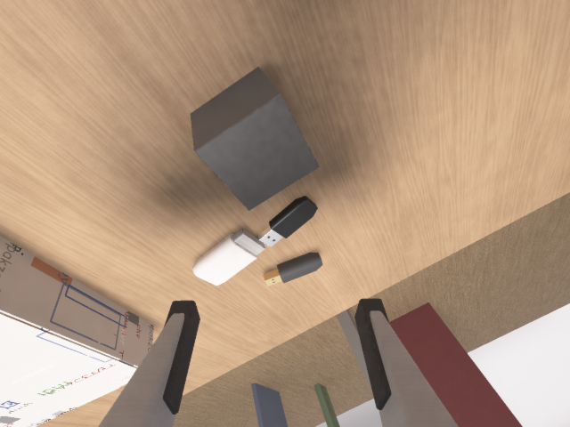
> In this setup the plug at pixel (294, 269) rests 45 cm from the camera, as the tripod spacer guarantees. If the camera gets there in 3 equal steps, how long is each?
It works out to 15 cm.
